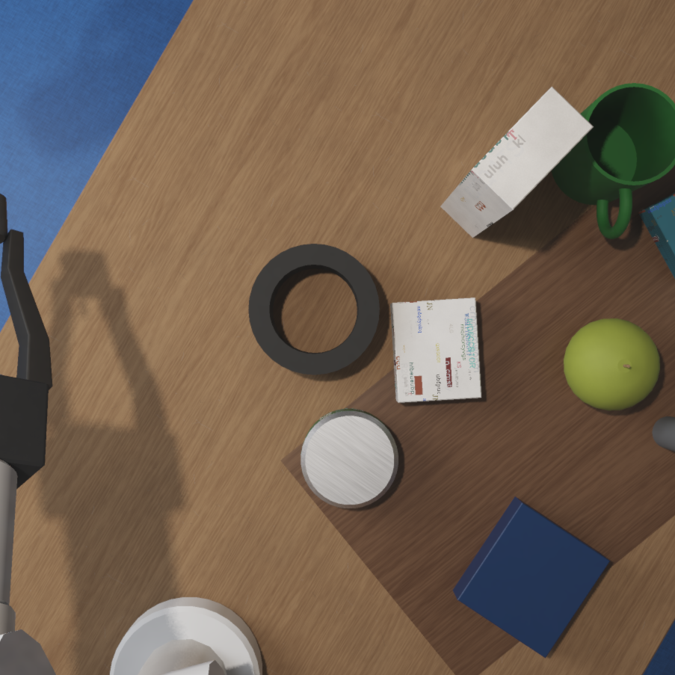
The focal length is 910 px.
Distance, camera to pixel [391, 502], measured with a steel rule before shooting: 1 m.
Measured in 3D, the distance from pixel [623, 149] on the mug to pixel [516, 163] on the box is 0.277 m.
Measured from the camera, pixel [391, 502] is 1 m away.
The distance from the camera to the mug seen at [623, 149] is 0.996 m.
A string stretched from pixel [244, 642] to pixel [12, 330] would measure 0.42 m.
